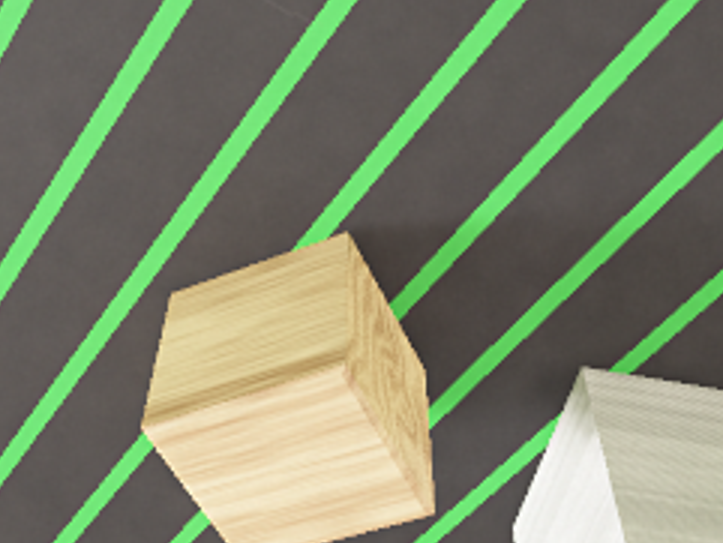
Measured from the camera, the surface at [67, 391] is 18.7 centimeters away.
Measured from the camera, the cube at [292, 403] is 14.6 centimeters away.
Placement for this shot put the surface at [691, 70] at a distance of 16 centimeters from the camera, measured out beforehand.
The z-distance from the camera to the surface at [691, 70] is 16 centimeters.
